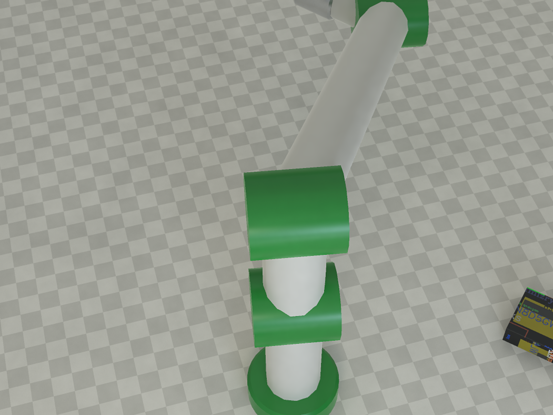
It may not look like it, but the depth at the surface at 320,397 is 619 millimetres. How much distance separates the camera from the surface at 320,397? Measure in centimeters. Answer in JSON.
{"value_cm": 61.9}
